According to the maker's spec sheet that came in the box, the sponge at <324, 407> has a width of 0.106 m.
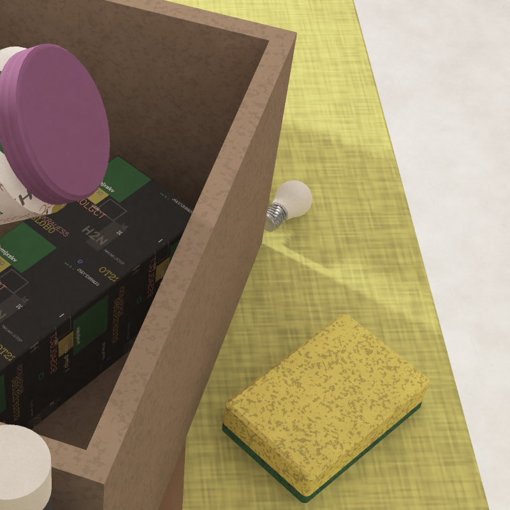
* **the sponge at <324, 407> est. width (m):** 0.106
